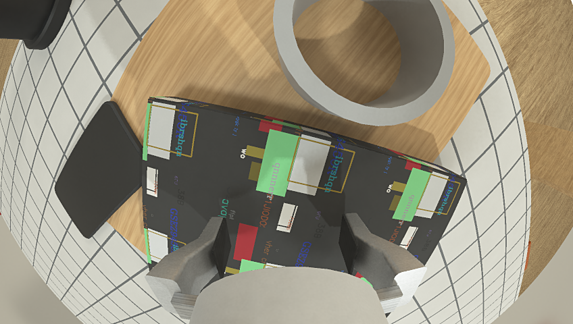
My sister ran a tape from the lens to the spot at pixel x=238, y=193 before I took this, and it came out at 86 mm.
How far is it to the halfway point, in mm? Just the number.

43

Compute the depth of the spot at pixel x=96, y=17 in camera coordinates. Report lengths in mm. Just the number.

81

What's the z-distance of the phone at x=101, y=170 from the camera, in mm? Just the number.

101

